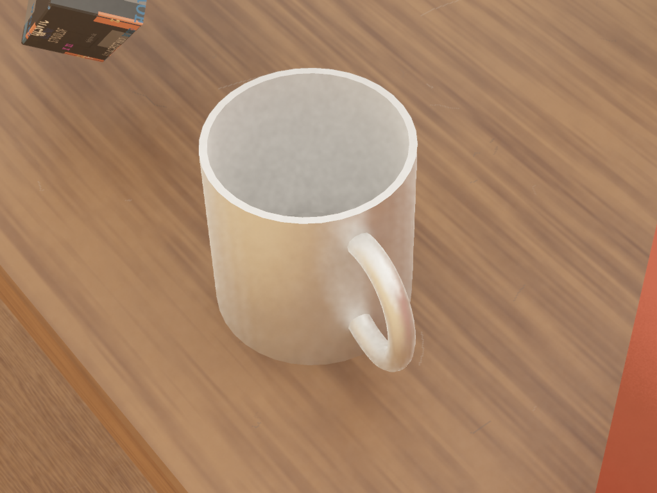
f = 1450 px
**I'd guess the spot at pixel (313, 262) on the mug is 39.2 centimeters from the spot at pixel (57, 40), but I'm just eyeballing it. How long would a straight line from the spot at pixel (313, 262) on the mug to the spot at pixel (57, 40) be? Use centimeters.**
approximately 19.1 centimeters

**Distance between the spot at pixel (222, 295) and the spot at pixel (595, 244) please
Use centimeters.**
approximately 16 centimeters

